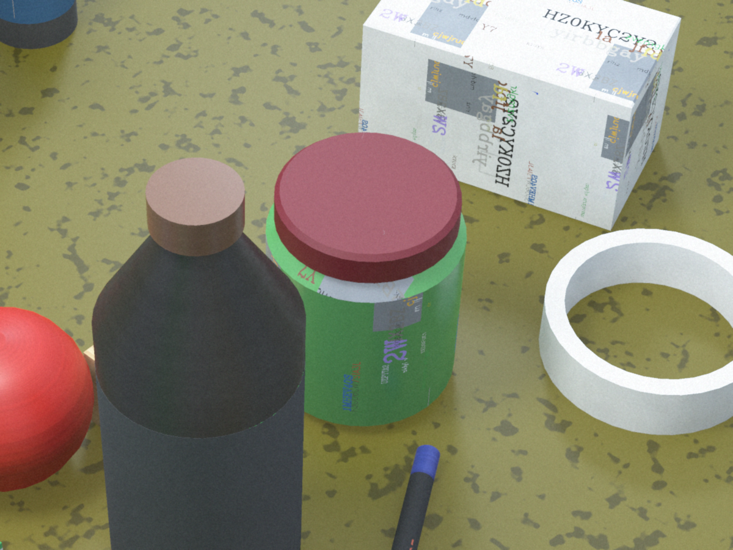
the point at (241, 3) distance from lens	38.3 in.
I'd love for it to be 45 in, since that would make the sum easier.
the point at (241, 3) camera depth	38.3 in.
